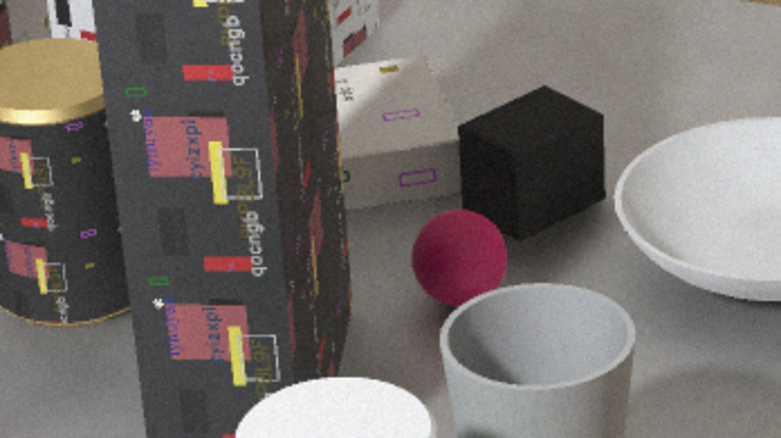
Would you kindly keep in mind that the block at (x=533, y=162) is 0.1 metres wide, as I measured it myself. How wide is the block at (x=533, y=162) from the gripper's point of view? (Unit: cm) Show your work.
Actual size = 10.0 cm, as given
So the width is 10.0 cm.
